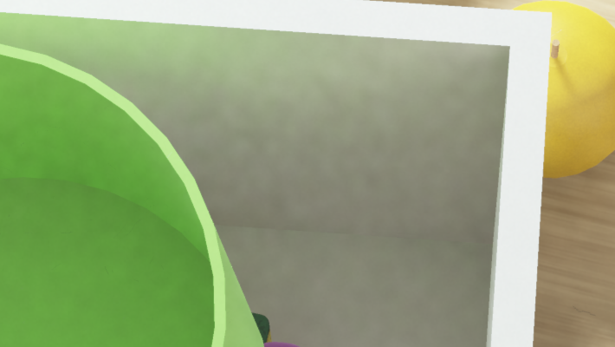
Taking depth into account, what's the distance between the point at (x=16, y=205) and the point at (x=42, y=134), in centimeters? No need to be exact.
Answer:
About 4 cm.
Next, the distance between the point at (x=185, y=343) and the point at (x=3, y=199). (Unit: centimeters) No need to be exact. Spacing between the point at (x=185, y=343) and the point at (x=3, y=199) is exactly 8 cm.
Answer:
8 cm.
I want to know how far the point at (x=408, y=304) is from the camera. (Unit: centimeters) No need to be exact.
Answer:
About 102 cm.
